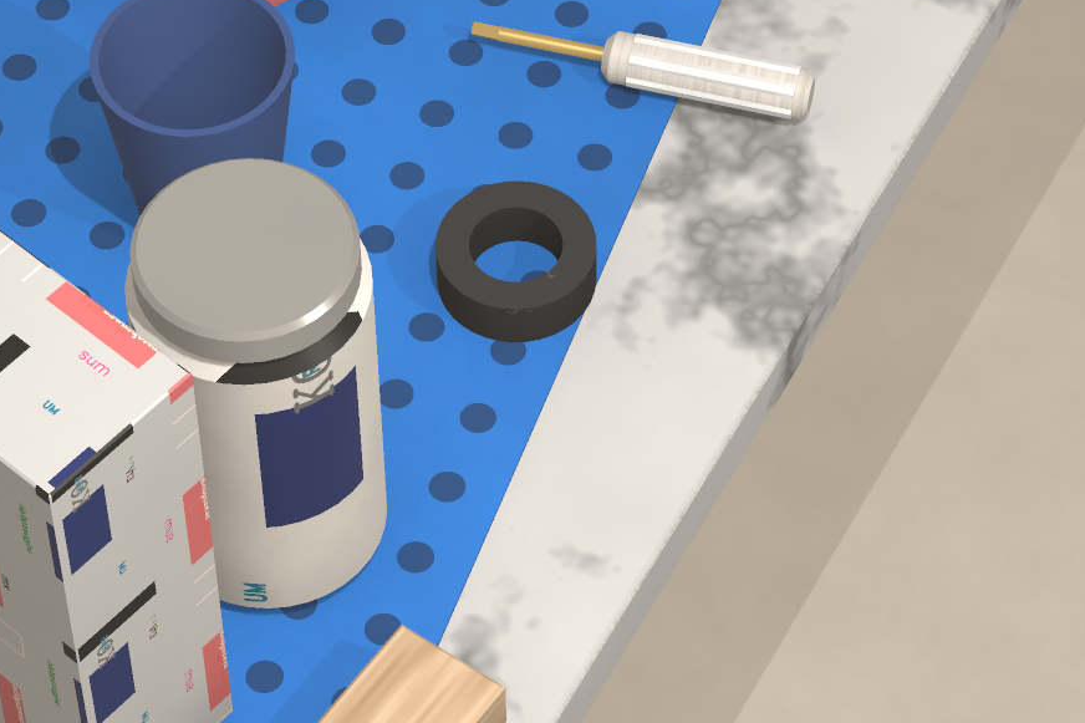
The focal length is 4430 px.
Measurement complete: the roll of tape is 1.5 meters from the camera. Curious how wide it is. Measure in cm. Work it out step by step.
Depth = 150.0 cm (from the question)
Endpoints: (437, 261), (596, 261)
Size in the image = 596 - 437 = 159 px
True size = depth · size in the image / focal length = 150.0 · 159 / 4430 = 5.4 cm
